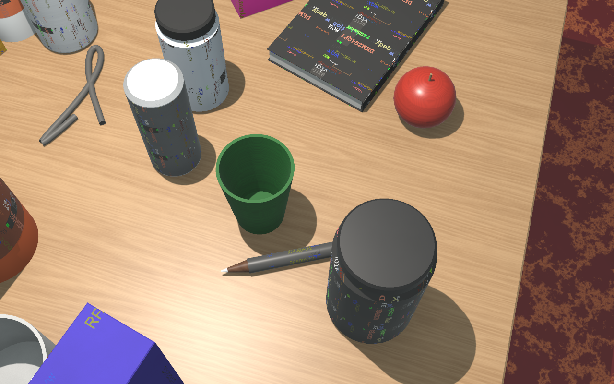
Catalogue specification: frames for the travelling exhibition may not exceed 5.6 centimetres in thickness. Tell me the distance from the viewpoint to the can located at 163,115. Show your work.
Real size: about 5.1 cm
Edge pixels: (138, 127), (190, 107)
Size in the image = sqrt((190 - 138)^2 + (127 - 107)^2) = 56 px
Focal length: about 690 px
Distance = focal length * real size / size in the image = 690 * 5.1 / 56 = 62.8 cm
